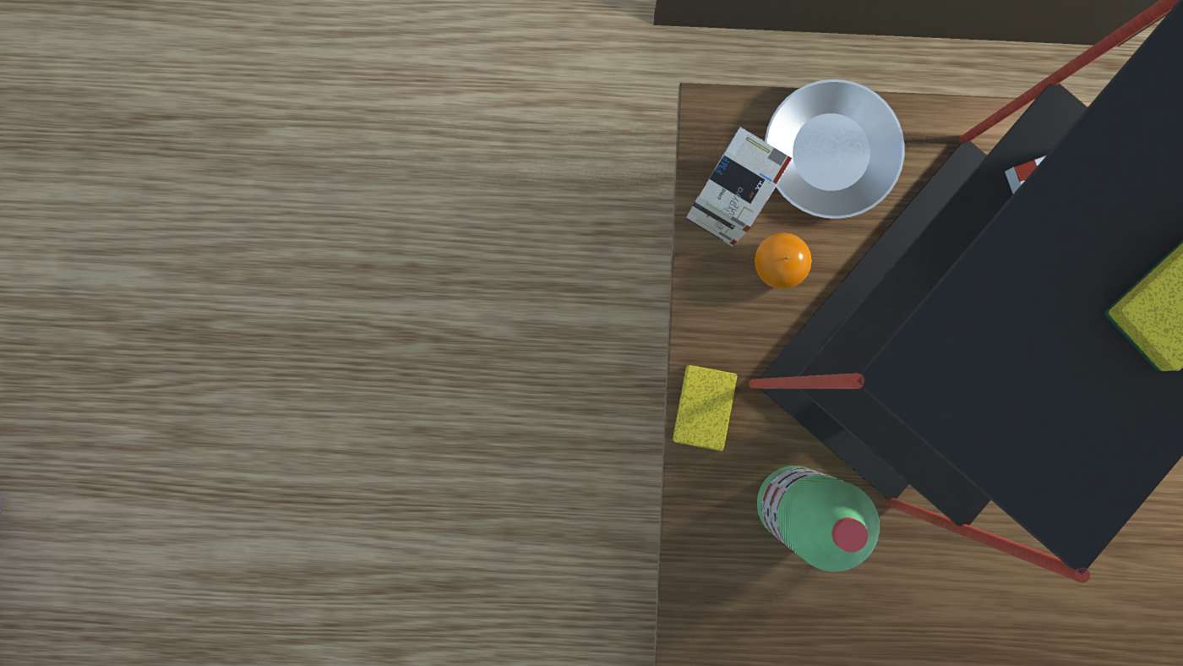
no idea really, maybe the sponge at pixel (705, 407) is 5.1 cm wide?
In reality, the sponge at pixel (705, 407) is 5.8 cm wide.
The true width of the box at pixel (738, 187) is 6.3 cm.
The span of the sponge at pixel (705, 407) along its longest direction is 8.8 cm.
